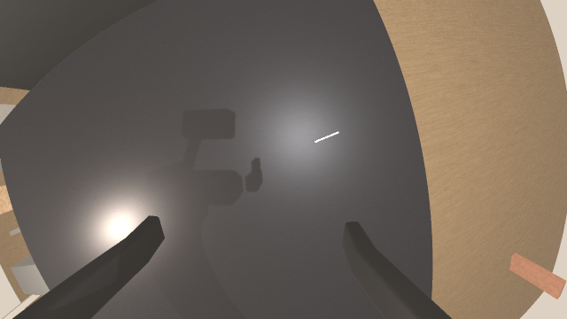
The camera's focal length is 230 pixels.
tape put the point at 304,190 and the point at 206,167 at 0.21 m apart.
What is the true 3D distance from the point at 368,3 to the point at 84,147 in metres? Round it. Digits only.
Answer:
0.79
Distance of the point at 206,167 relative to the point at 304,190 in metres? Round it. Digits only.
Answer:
0.21
